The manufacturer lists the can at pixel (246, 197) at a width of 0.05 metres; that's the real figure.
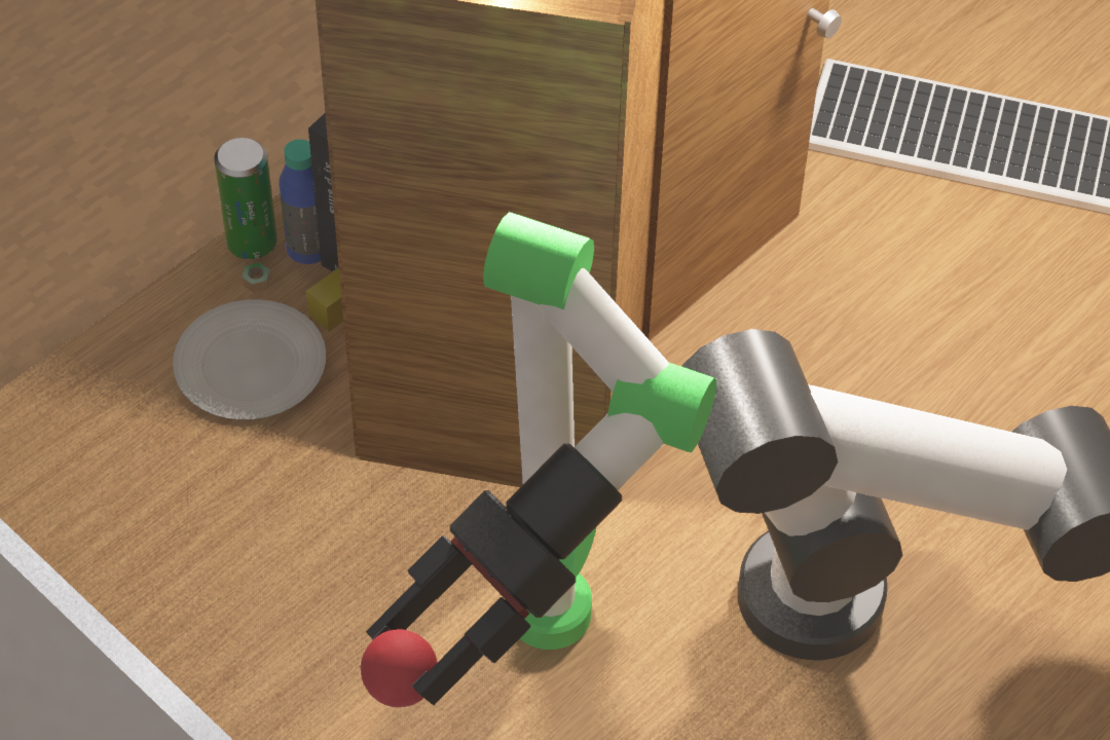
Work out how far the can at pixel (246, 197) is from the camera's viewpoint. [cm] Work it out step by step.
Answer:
Physical span = 5.0 cm (your figure)
Endpoints: (220, 202), (271, 195)
Apparent span = sqrt((271 - 220)**2 + (202 - 195)**2) = 51 px
Focal length ~ 2370 px
Distance = focal length * physical span / apparent span = 2370 * 5.0 / 51 = 232.4 cm
